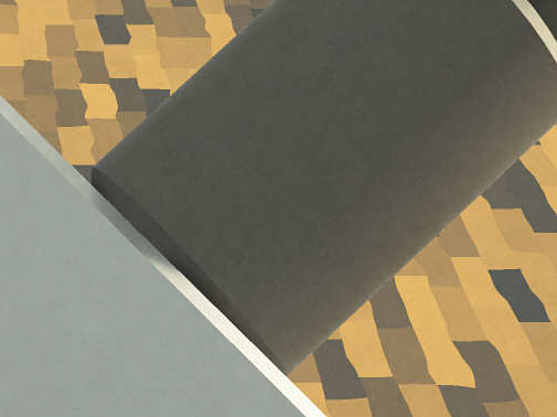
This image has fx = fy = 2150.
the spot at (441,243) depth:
124.2 inches
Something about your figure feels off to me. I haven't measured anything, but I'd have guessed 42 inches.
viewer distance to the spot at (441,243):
124.2 inches
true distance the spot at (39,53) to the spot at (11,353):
135.7 inches
